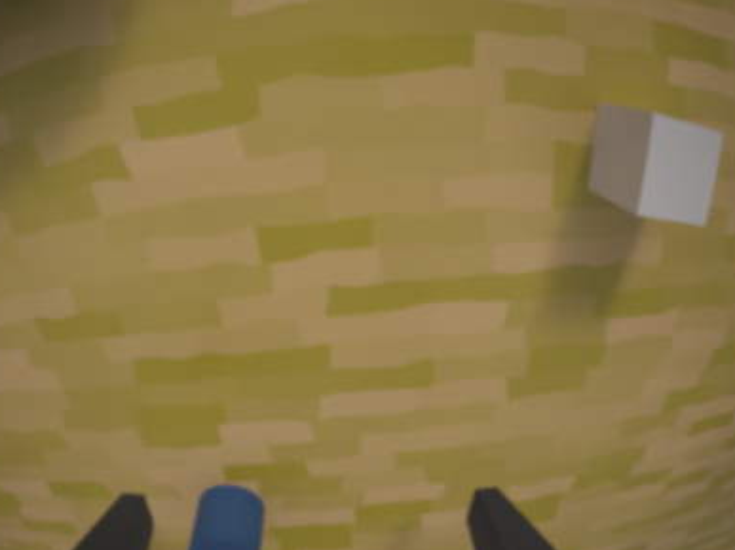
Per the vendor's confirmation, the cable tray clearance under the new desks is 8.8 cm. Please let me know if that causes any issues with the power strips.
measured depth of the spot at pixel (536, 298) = 12 cm
